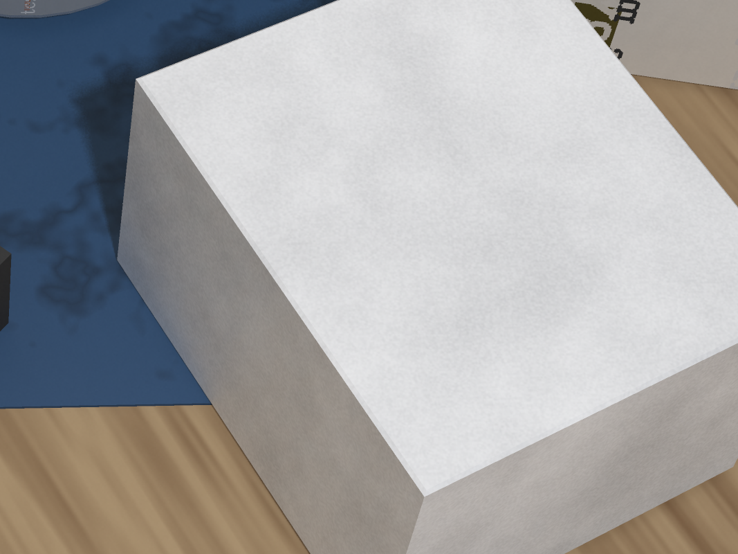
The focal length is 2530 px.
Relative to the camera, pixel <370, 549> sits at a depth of 20.4 in.
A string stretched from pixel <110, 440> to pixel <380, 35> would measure 4.2 in.
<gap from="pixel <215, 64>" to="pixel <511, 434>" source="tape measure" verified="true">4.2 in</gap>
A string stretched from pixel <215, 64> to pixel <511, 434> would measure 4.2 in.
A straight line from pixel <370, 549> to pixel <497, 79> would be 4.2 in long.
